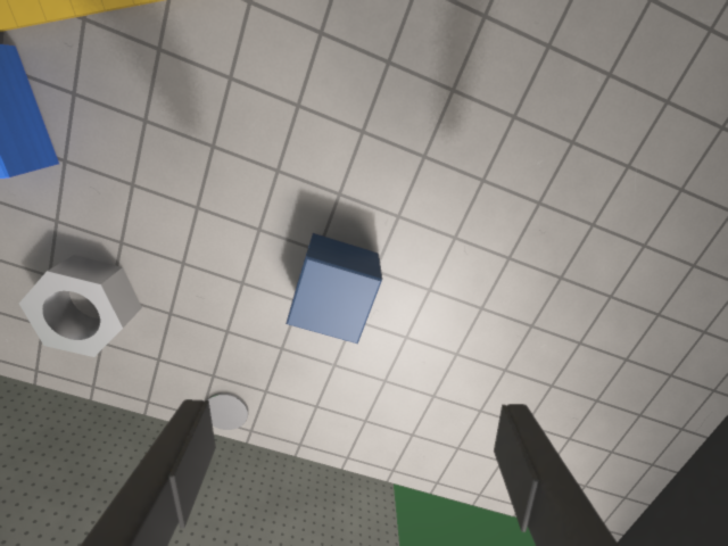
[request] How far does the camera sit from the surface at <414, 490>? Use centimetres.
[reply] 145.3 cm
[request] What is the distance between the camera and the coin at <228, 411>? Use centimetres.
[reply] 20.4 cm
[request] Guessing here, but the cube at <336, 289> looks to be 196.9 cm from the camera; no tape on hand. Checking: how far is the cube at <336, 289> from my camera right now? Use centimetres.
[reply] 15.4 cm
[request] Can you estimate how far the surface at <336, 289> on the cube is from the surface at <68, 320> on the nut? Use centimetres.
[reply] 11 cm
